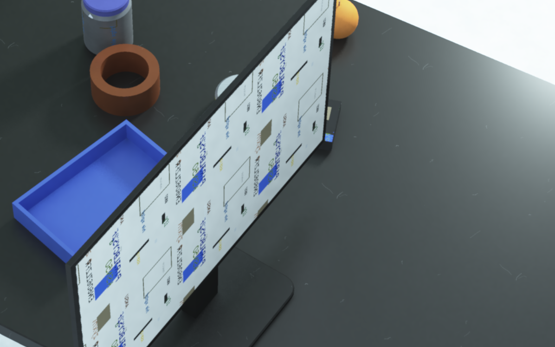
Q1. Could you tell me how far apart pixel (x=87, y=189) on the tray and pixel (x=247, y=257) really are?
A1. 0.27 m

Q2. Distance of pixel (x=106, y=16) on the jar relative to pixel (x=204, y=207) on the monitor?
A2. 0.55 m

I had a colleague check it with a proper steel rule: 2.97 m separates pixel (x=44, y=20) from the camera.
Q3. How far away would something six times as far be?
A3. 17.82 m

